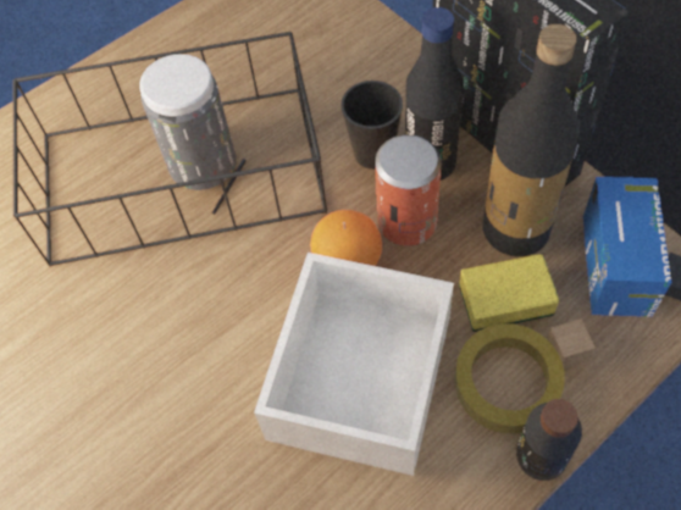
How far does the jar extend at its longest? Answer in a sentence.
The true length of the jar, not its pixel size, is 138 millimetres.
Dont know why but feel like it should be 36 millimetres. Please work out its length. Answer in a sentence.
The true length of the jar, not its pixel size, is 138 millimetres.
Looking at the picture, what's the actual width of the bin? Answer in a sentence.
Width-wise, the bin comes in at 150 millimetres.
